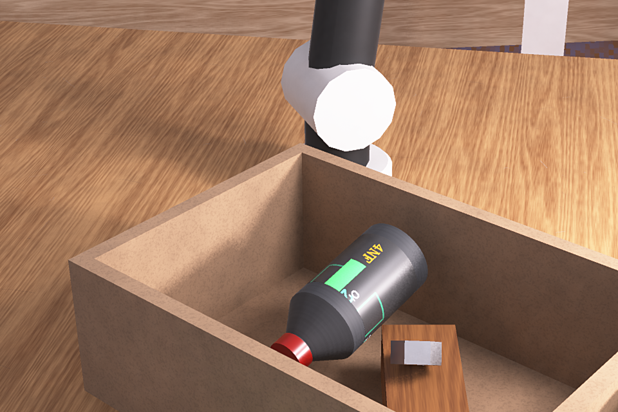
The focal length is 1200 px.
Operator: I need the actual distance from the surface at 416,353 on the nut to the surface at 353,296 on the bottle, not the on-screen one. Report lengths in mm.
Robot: 70 millimetres
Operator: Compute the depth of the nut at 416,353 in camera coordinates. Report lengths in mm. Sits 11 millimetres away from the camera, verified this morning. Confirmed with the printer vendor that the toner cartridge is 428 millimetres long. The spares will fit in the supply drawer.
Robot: 11 millimetres can't be right. It looks like about 859 millimetres.
